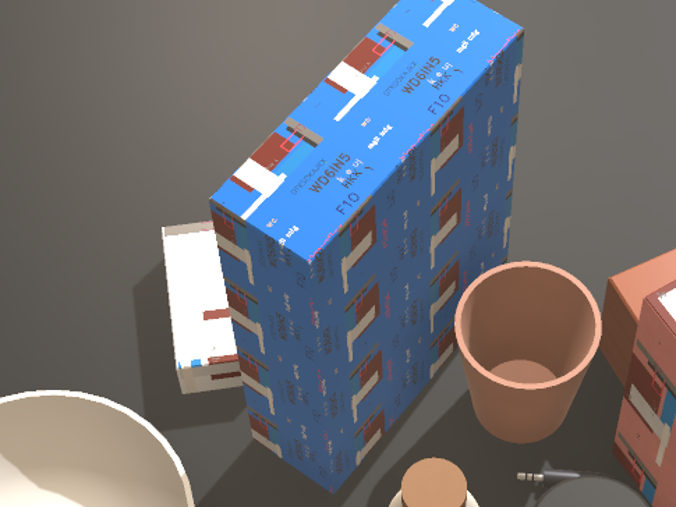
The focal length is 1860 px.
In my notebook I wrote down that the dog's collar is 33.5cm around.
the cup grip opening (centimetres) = 7.1
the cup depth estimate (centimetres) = 100.5
